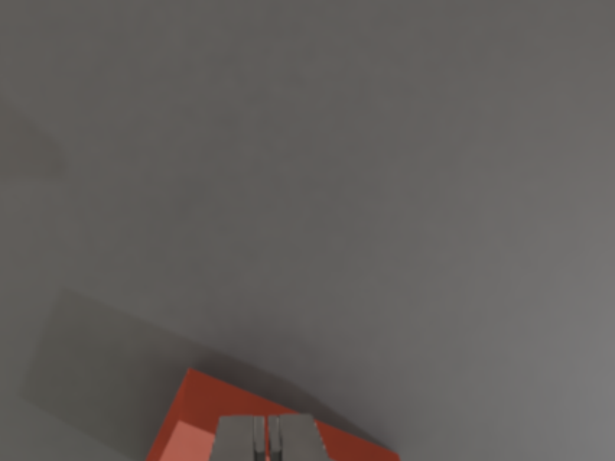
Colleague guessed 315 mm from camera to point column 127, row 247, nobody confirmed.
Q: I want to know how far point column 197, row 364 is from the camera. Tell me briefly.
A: The camera sees point column 197, row 364 at a depth of 227 mm.
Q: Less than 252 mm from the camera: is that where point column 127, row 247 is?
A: Yes.
